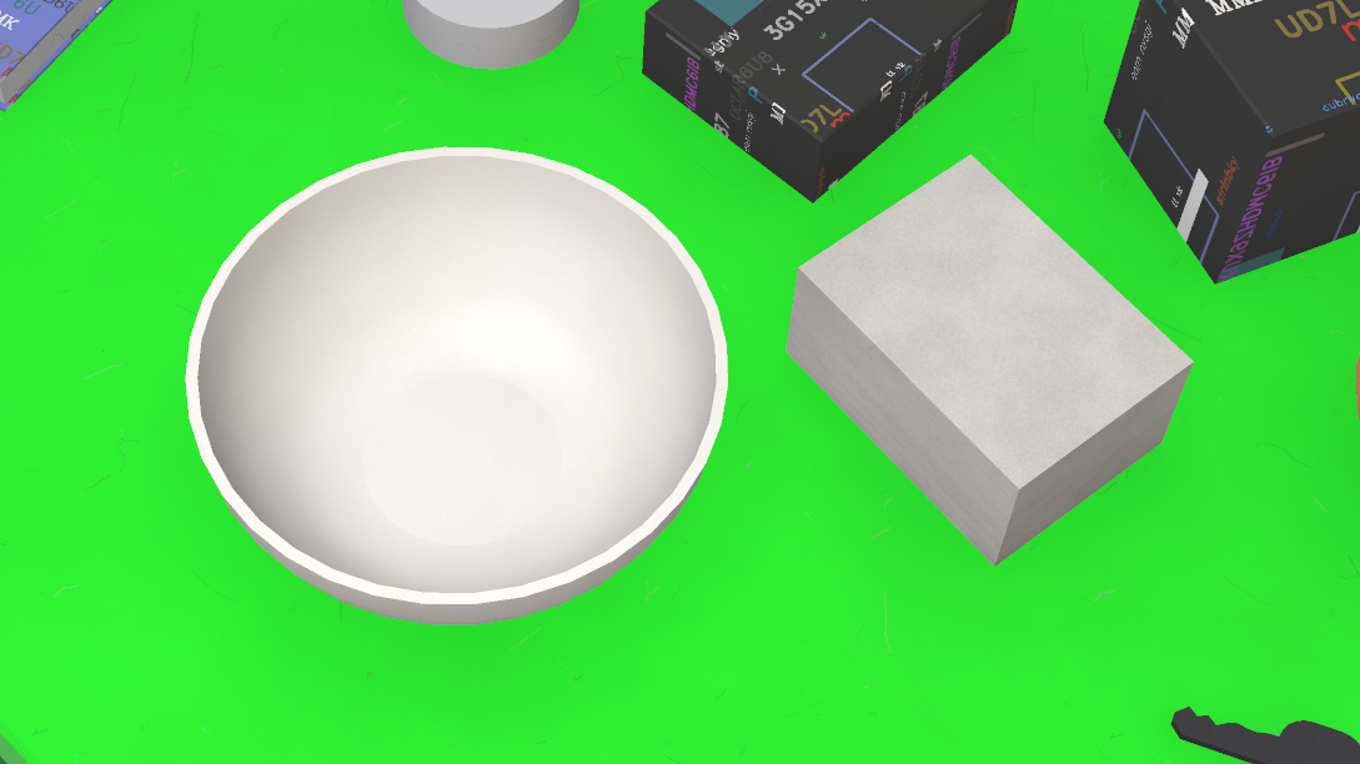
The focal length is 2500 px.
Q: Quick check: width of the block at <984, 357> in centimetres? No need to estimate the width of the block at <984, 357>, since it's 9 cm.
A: 9
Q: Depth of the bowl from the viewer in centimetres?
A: 65
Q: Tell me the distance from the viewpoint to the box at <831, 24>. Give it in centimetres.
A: 69
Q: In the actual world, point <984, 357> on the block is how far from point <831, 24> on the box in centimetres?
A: 12
